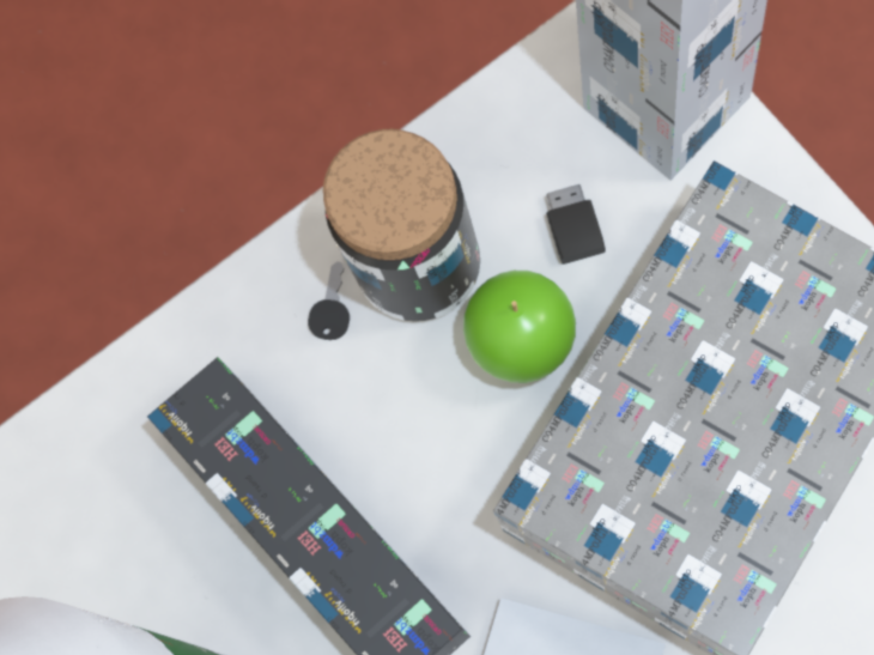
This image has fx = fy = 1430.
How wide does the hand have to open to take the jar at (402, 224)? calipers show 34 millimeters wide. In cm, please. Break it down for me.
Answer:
True size: about 3.4 cm (from the question)
Answer: 3.4 cm
